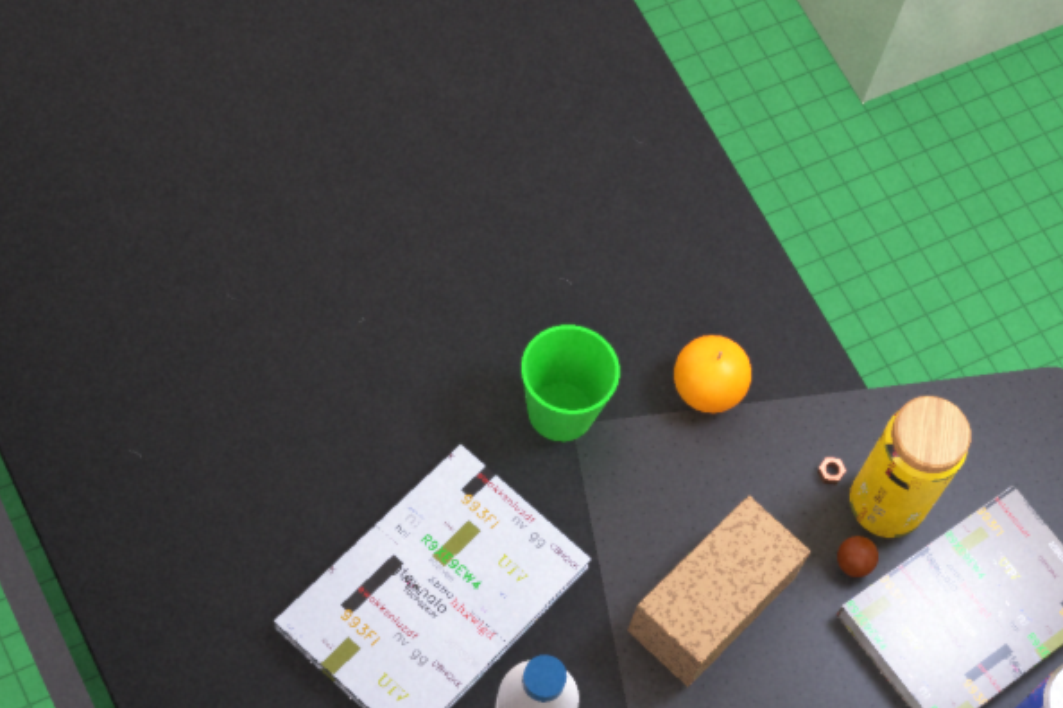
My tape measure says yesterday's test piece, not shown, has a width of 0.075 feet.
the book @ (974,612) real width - 0.4 feet.
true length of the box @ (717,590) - 0.5 feet.
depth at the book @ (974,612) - 5.3 feet.
